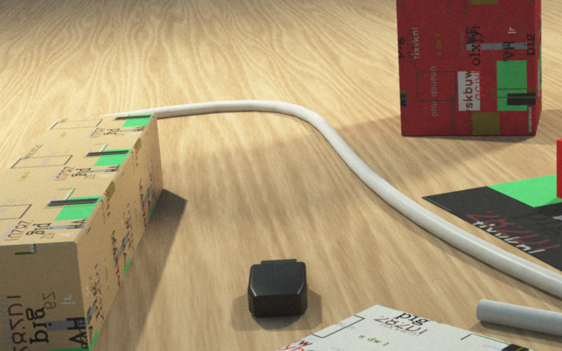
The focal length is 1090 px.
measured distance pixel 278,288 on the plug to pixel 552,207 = 14.6 centimetres
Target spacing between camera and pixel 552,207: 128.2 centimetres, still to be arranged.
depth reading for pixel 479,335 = 30.2 centimetres
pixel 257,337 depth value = 33.5 centimetres
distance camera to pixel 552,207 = 44.1 centimetres
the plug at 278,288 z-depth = 34.8 centimetres
